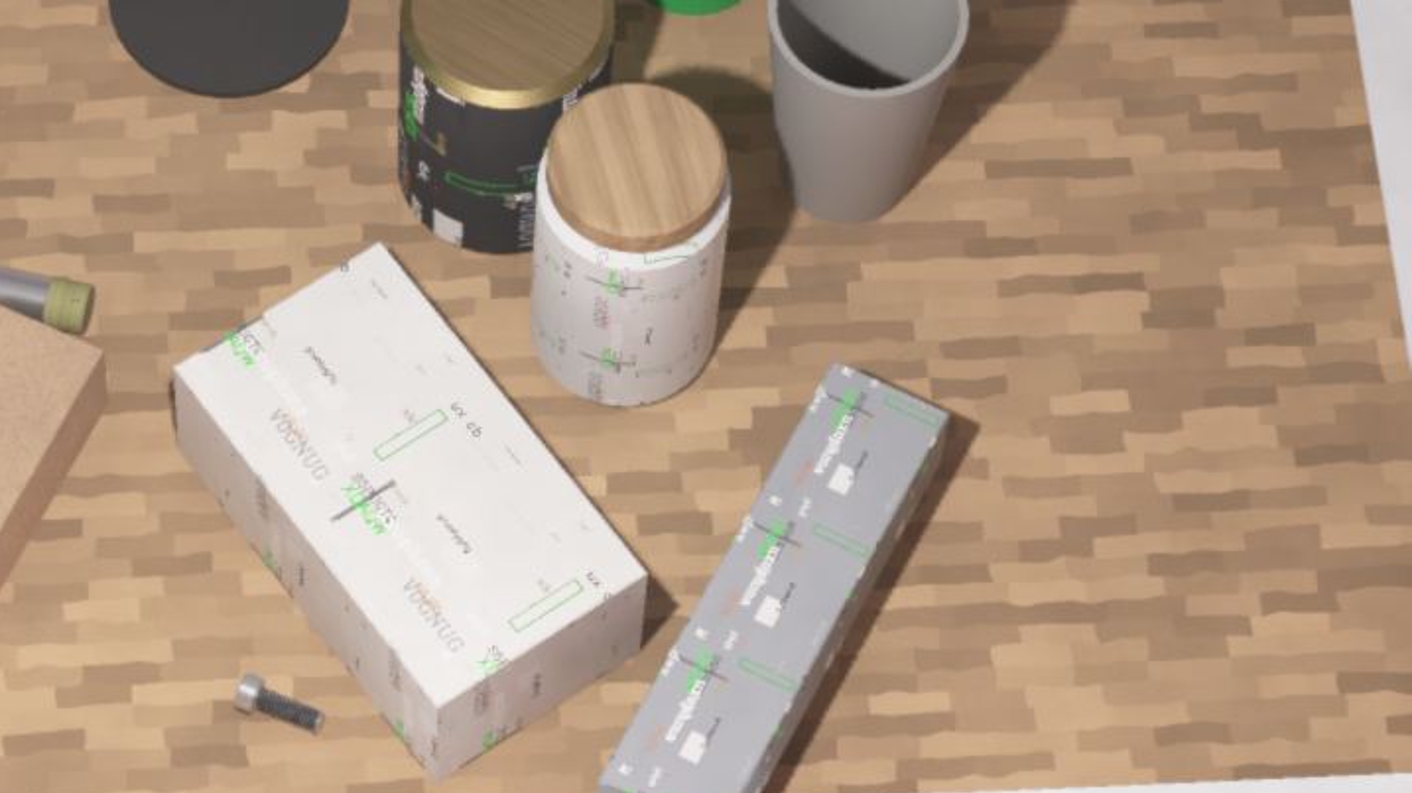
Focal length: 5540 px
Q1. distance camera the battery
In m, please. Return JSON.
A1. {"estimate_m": 1.94}

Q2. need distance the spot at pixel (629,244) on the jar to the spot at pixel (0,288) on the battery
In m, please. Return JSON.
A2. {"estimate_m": 0.24}

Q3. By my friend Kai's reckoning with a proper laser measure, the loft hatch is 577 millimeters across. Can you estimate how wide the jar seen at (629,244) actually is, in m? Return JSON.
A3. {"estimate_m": 0.06}

